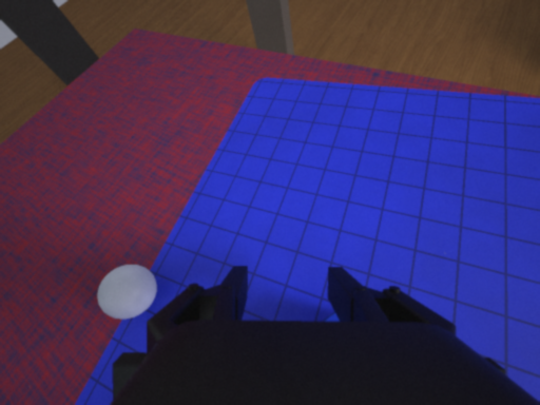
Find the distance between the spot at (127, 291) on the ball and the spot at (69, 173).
21.3 cm.

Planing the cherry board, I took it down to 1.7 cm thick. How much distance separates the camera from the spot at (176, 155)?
28.7 cm.

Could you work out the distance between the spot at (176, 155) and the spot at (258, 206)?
12.1 cm.

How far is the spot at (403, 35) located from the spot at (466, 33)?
36.5 cm.

